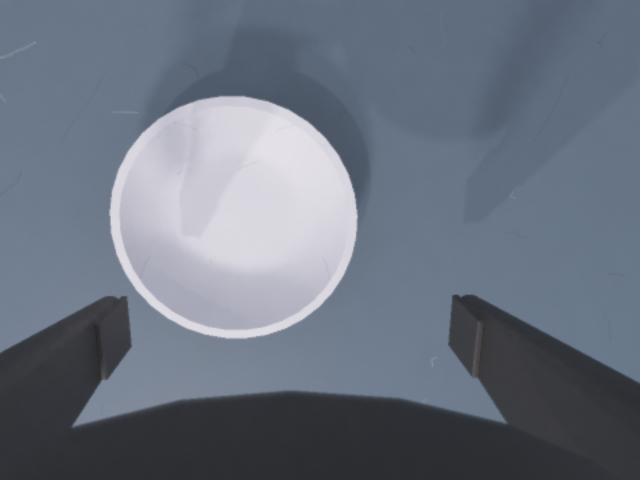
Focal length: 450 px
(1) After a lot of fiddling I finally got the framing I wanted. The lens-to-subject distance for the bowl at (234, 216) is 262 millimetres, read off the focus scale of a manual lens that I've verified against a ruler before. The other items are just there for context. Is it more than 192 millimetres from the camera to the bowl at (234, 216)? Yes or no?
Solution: Yes.
